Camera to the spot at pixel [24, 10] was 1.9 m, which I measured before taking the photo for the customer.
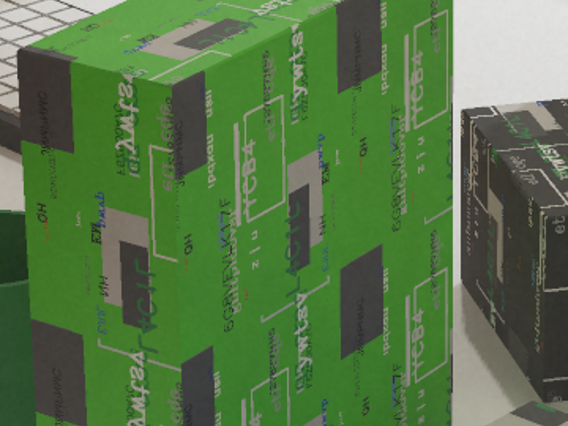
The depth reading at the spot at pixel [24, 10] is 1.9 m.
